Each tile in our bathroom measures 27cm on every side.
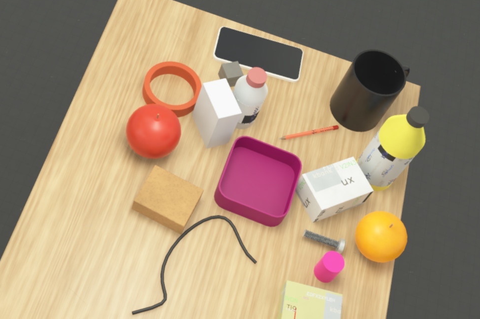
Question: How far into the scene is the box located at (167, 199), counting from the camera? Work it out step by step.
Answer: Physical size ≈ 8.3 cm
Edges: (142, 186), (192, 212)
Apparent size = sqrt((192 - 142)^2 + (212 - 186)^2) = 56 px
Focal length ≈ 820 px
Depth = focal length * physical size / apparent size = 820 * 8.3 / 56 = 121.5 cm
